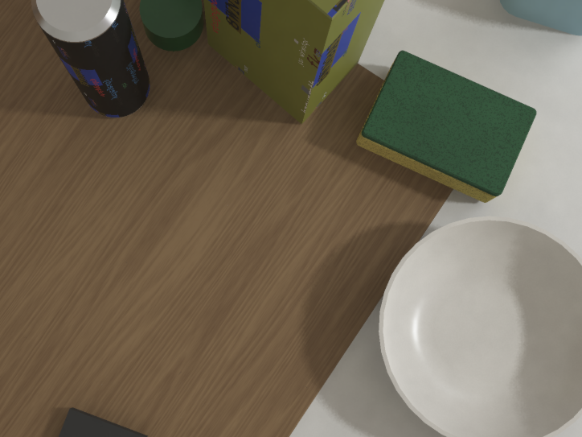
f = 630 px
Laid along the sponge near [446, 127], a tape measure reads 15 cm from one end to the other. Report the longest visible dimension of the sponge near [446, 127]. 15 cm
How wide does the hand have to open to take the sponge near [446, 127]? 10.3 cm
